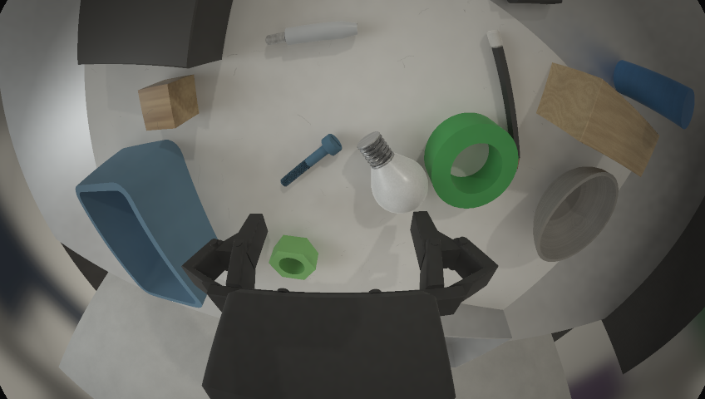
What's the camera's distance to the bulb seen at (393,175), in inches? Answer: The bulb seen at (393,175) sits about 4.7 inches away.
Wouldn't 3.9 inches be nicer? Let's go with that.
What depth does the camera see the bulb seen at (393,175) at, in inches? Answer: Roughly 4.7 inches.
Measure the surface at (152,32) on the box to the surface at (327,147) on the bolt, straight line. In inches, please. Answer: About 4.4 inches, straight-line.
